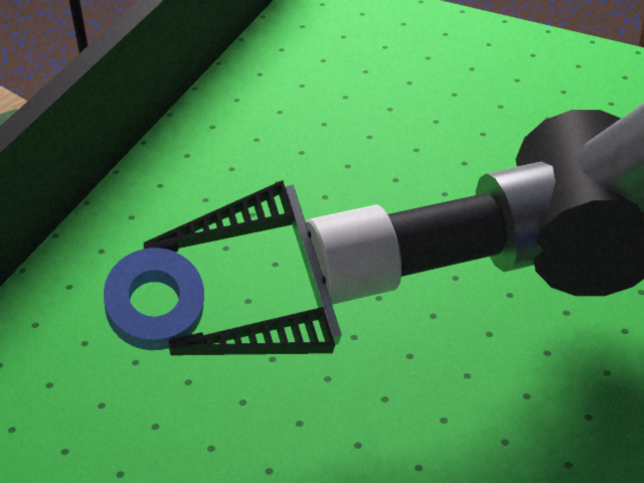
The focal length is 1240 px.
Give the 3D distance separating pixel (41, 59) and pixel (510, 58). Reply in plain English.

Around 1.67 metres, point to point.

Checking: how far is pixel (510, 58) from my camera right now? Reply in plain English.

Close to 1.18 metres.

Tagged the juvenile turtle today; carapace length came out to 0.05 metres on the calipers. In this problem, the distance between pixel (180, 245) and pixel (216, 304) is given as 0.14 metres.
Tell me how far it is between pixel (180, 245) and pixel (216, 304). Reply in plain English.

You said it's 0.14 metres.

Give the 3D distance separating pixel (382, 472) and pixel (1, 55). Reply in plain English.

Straight line: 1.94 metres.

